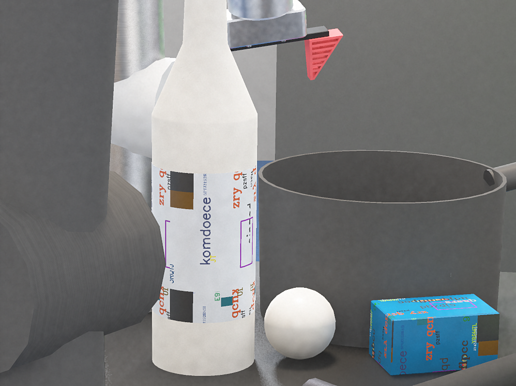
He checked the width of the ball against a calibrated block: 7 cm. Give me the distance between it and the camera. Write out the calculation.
Real size ≈ 7.0 cm (from the question)
Edge pixels: (264, 323), (335, 323)
Size in pixels = 335 - 264 = 71 px
Focal length ≈ 1670 px
Distance from the camera = focal length · real size / size in pixels = 1670 · 7.0 / 71 = 164.6 cm
